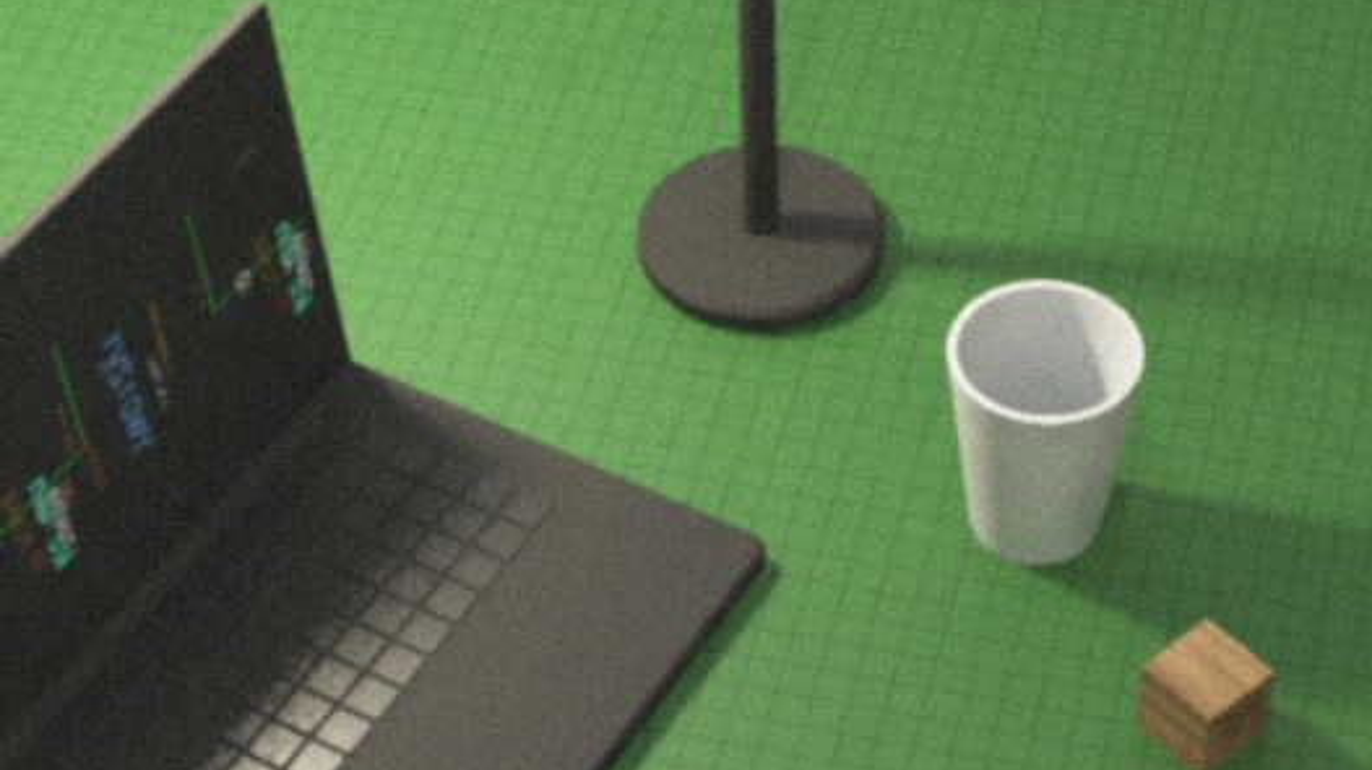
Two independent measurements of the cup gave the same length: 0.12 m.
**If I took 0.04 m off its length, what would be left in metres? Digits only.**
0.08

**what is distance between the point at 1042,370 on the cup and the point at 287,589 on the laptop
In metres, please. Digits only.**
0.33

